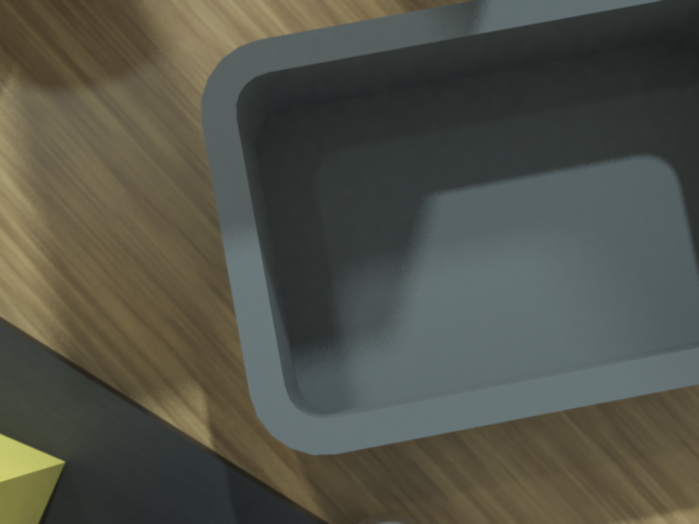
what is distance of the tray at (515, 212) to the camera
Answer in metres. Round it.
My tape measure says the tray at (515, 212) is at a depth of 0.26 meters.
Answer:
0.26 meters
